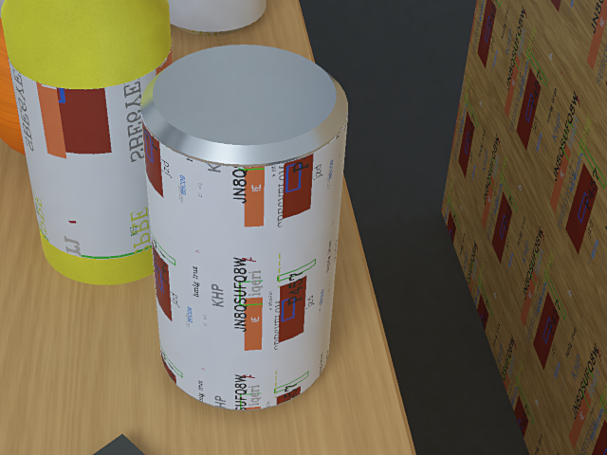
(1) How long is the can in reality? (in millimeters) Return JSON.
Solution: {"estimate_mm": 132}
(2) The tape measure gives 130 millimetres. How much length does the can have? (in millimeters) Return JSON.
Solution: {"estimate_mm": 130}
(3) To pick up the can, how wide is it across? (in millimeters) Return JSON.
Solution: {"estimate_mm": 62}
